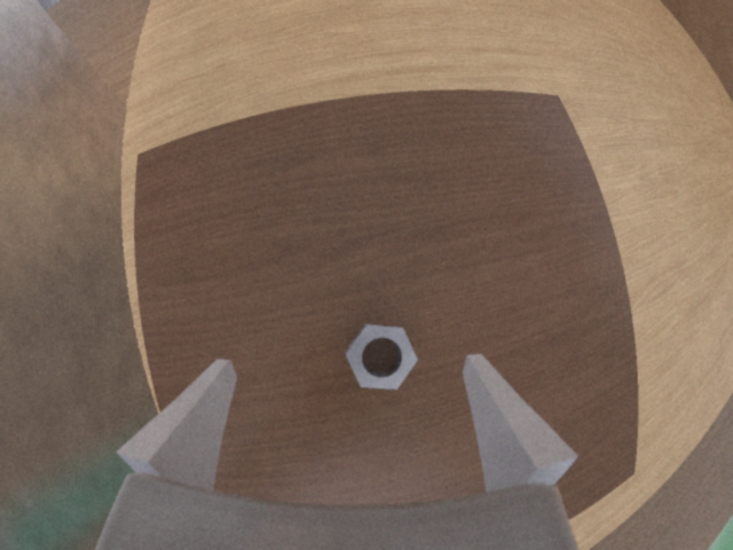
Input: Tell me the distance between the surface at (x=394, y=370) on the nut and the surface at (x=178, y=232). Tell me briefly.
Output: Looks like 186 millimeters.
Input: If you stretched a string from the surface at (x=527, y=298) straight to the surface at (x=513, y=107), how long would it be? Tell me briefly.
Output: Around 180 millimeters.
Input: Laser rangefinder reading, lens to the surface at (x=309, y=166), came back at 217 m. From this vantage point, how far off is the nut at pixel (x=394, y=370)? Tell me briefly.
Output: Roughly 186 millimeters.
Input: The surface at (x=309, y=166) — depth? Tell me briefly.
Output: 217 m can't be right. It looks like about 217 millimeters.
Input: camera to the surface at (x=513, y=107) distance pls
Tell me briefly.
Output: 241 millimeters or so.
